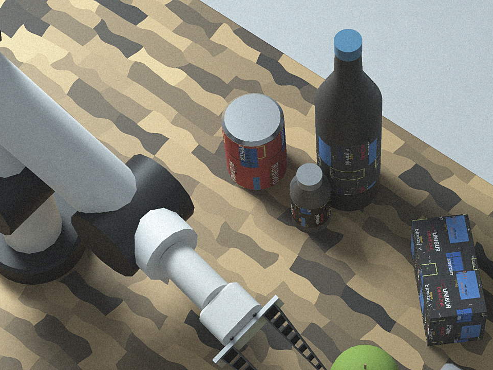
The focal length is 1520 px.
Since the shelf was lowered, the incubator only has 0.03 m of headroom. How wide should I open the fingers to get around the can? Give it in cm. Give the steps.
Distance from the camera ≈ 179.4 cm
Edge pixels: (223, 143), (285, 139)
Apparent size = √((285 - 223)² + (143 - 139)²) = 62 px
Actual size = distance from the camera · apparent size / focal length = 179.4 · 62 / 1520 = 7.3 cm
